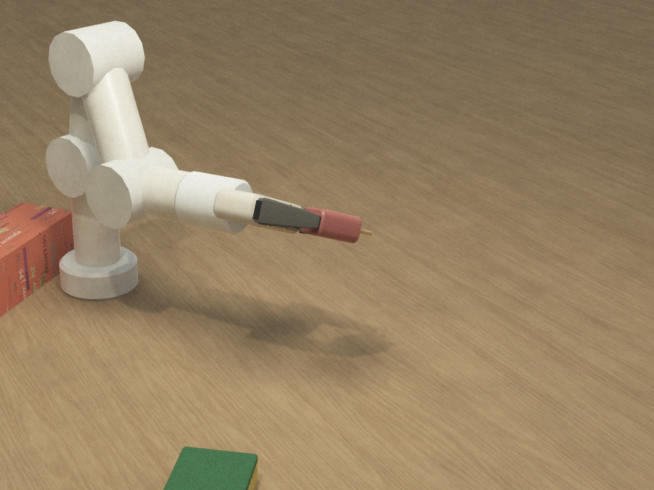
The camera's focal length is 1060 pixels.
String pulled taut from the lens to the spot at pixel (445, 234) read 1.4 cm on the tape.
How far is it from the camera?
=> Roughly 1.431 m. The 1.4 cm figure must have the wrong number or unit.
